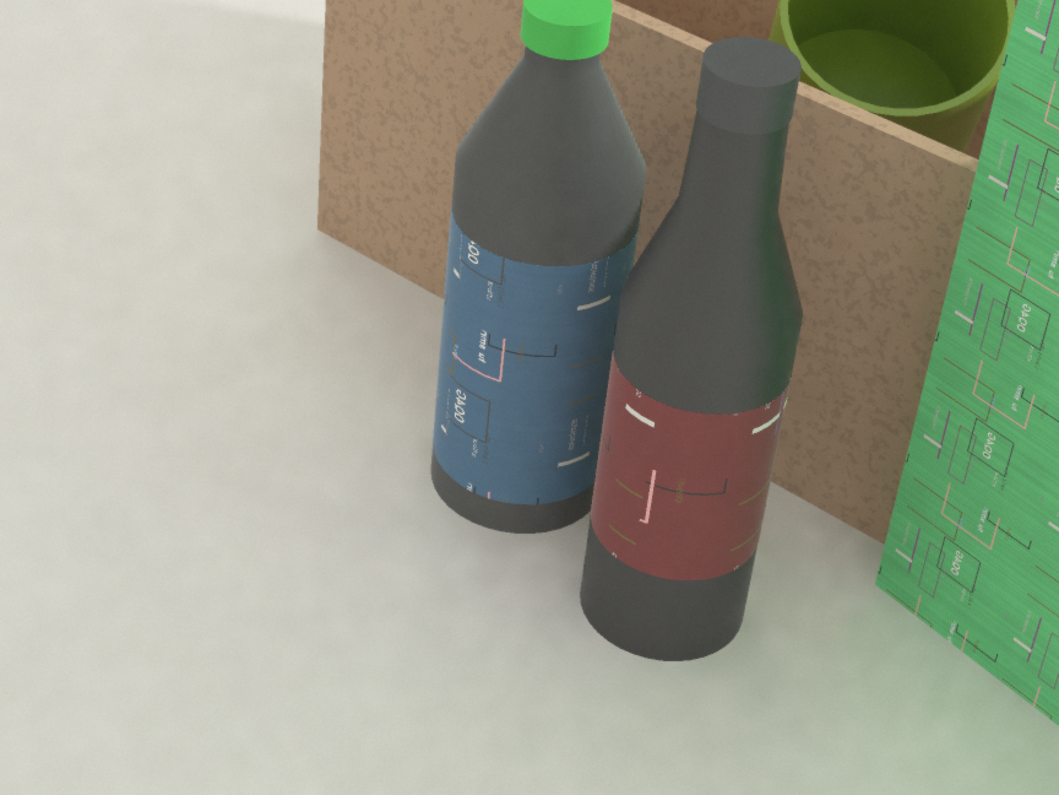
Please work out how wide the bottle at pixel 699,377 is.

58 millimeters.

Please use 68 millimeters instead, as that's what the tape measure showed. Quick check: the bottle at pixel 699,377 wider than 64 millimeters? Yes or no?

Yes.

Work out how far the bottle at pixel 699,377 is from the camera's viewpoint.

856 millimeters.

